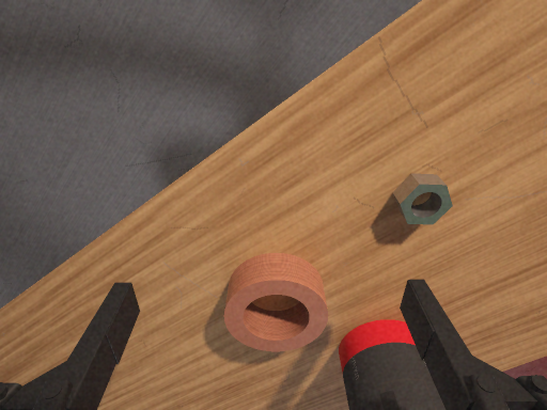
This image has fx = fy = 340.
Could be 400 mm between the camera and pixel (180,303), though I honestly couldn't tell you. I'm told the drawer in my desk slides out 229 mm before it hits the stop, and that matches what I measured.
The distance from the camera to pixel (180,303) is 184 mm.
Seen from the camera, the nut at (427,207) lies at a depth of 148 mm.
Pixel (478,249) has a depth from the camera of 166 mm.
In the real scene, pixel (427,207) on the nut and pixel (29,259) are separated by 192 mm, point to point.
